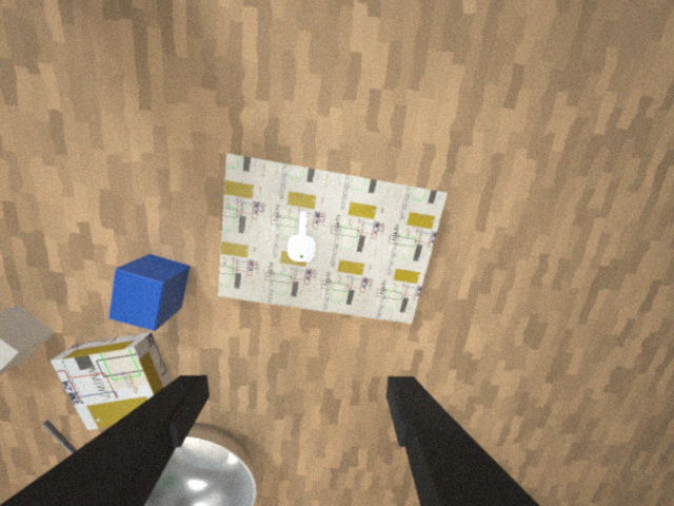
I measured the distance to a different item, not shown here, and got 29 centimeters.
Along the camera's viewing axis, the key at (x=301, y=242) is 26.2 centimeters out.
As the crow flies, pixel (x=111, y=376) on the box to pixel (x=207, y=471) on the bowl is 19 centimeters.
